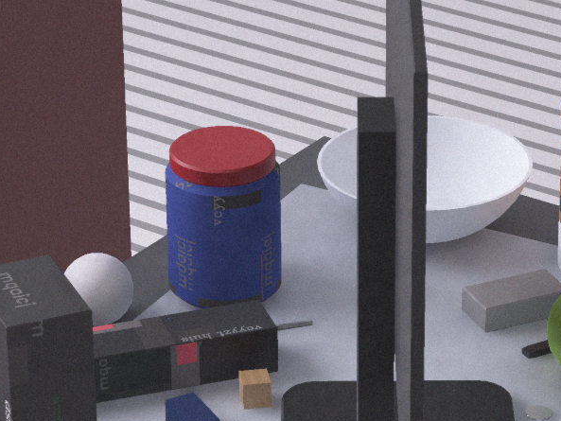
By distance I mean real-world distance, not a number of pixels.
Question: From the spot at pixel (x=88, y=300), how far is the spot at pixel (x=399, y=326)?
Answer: Roughly 0.38m in a straight line.

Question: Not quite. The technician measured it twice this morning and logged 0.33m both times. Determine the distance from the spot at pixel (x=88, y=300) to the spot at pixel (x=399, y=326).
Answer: Using the given value, 0.33m.

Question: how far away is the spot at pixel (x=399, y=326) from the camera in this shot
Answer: The camera is 1.68m from the spot at pixel (x=399, y=326).

